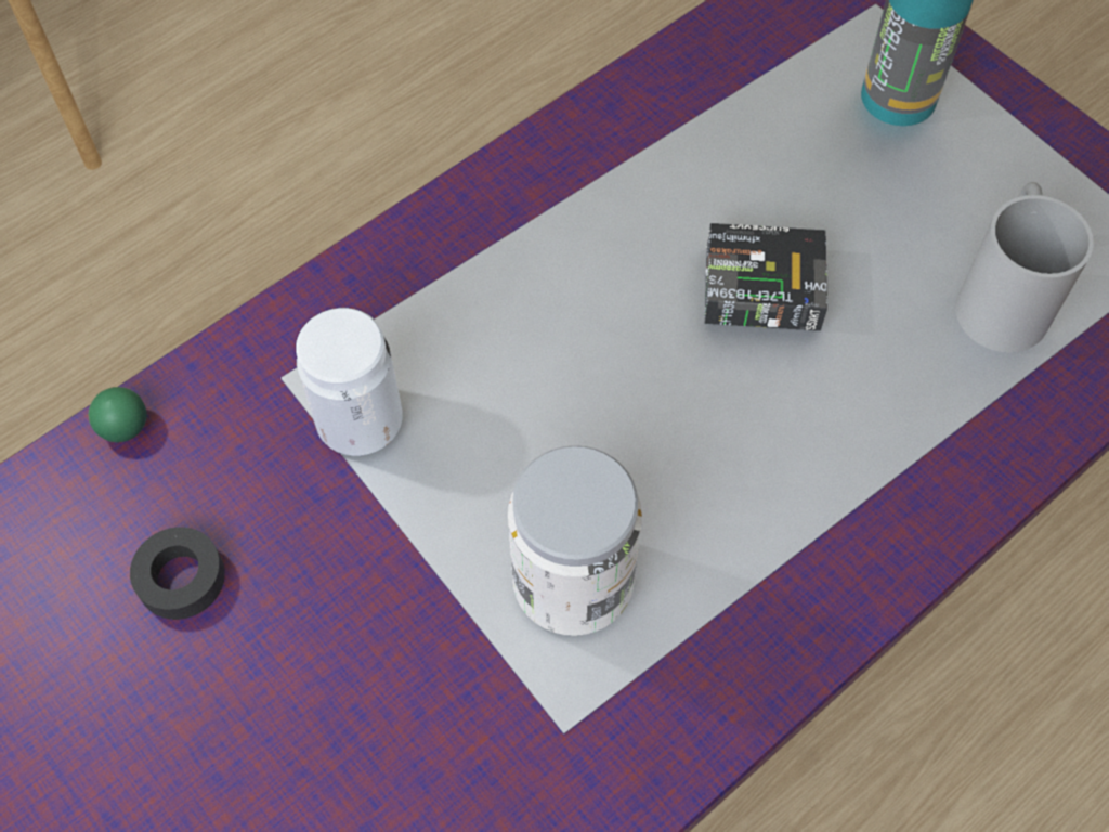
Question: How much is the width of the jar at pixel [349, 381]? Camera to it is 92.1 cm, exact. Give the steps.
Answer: Distance = 92.1 cm (your figure)
Edges: (307, 395), (393, 367)
Span in pixels = sqrt((393 - 307)^2 + (395 - 367)^2) = 90 px
Focal length: about 1390 px
Actual span = distance * span in pixels / focal length = 92.1 * 90 / 1390 = 6.0 cm
